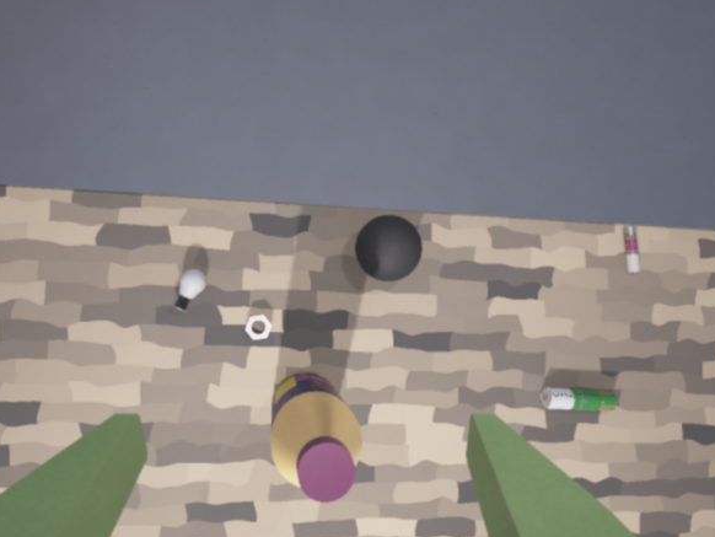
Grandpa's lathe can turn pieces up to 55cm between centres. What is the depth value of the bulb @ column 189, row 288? About 39.2cm.
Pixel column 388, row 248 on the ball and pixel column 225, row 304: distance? About 14.9cm.
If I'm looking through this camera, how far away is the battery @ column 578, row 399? About 44.4cm.
